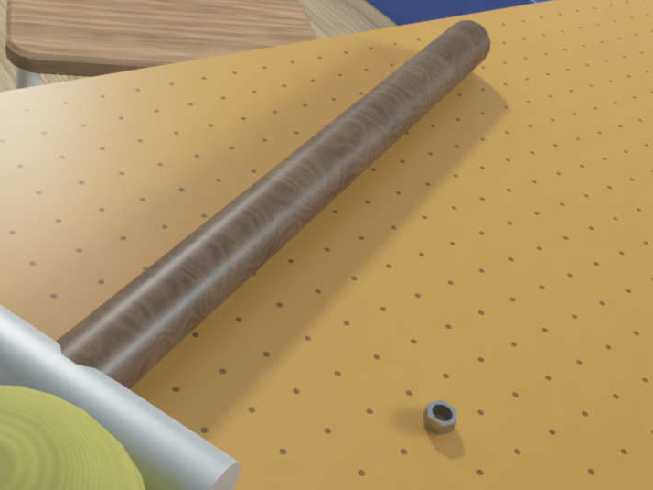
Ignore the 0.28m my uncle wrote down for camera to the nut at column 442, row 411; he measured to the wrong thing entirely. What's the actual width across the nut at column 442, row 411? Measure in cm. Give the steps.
Depth ≈ 29.8 cm
Edges: (425, 408), (455, 426)
Apparent size = sqrt((455 - 425)^2 + (426 - 408)^2) = 35 px
Focal length ≈ 930 px
Actual size = depth * apparent size / focal length = 29.8 * 35 / 930 = 1.1 cm
